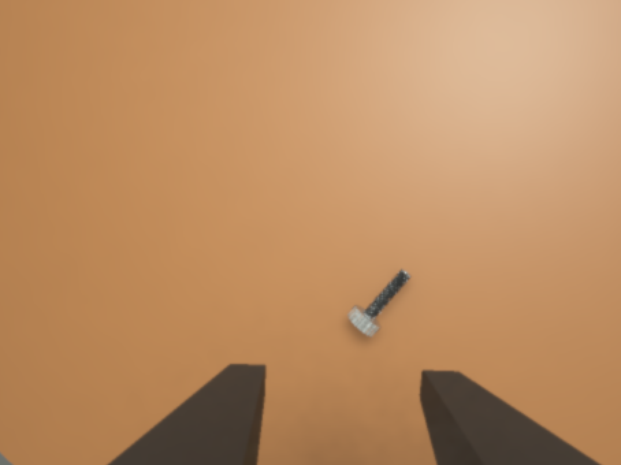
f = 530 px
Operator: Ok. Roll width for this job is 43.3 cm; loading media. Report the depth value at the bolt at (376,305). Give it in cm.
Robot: 22.5
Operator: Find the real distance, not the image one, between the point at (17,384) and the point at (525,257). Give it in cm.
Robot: 25.8
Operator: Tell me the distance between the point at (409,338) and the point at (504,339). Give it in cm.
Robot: 3.9
